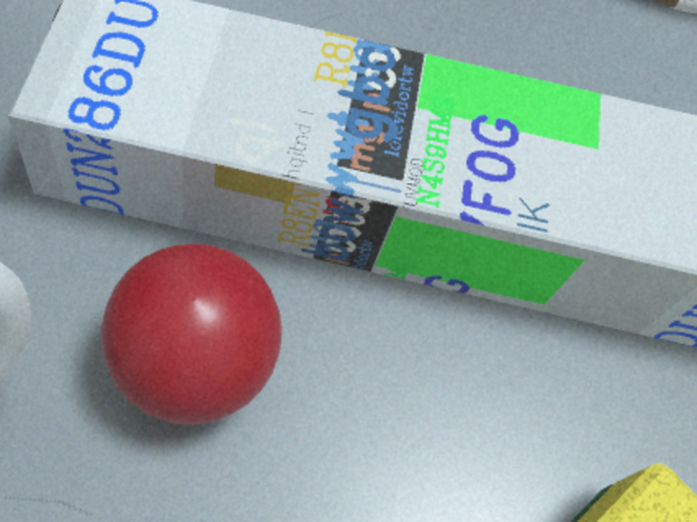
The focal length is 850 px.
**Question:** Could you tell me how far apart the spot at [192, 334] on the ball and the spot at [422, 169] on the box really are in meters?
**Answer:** It comes to 0.066 meters.

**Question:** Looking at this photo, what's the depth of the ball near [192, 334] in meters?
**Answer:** The ball near [192, 334] sits about 0.169 meters away.

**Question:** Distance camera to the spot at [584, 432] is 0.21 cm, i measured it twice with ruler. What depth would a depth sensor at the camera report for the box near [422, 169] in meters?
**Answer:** Approximately 0.197 meters.

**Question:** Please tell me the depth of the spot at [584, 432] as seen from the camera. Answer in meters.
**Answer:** Roughly 0.215 meters. The 0.21 cm figure must have the wrong number or unit.

